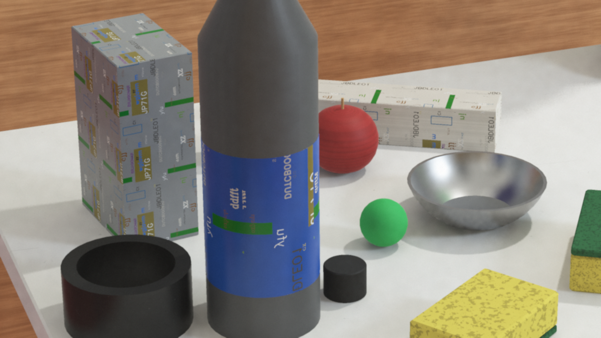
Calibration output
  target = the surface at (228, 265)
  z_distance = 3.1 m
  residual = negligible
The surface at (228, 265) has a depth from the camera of 3.1 m.
